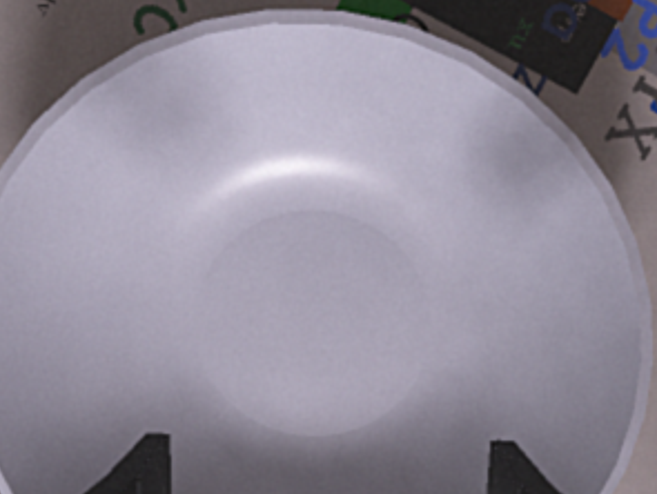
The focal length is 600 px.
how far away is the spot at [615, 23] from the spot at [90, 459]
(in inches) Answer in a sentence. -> Measured point to point, the spot at [90, 459] and the spot at [615, 23] are 7.9 in apart.
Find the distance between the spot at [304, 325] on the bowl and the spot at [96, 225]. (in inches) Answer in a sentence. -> From the spot at [304, 325] on the bowl to the spot at [96, 225] it is 2.7 in.
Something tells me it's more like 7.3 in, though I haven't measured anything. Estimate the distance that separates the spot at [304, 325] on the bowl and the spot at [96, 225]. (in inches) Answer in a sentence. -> From the spot at [304, 325] on the bowl to the spot at [96, 225] it is 2.7 in.
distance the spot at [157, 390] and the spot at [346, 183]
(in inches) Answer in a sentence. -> The direct distance between the spot at [157, 390] and the spot at [346, 183] works out to 3.5 in.
